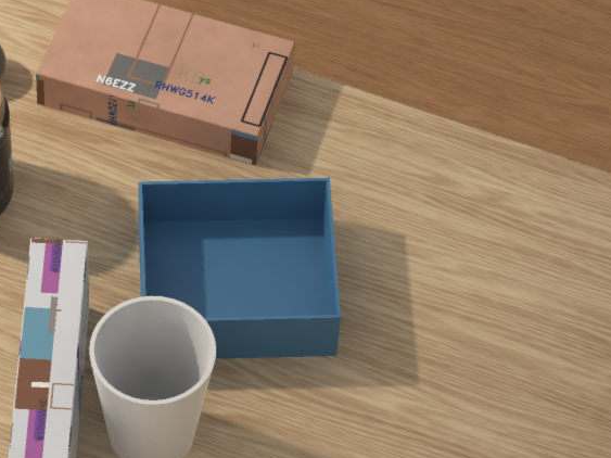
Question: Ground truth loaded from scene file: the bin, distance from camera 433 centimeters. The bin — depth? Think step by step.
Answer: Depth = 433.0 cm (from the question)
There's nothing to calculate: the depth is 433.0 cm.
